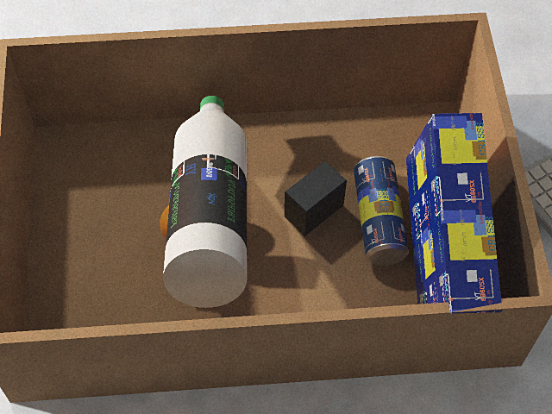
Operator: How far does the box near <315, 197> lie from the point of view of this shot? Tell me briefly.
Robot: Measured from the camera, the box near <315, 197> is 47.9 in away.
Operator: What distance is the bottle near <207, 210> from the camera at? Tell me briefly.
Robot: The bottle near <207, 210> has a depth from the camera of 41.7 in.
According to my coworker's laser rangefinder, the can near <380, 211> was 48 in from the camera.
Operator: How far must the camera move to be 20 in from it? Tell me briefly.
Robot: Going by the figure you gave, it's 28 in.
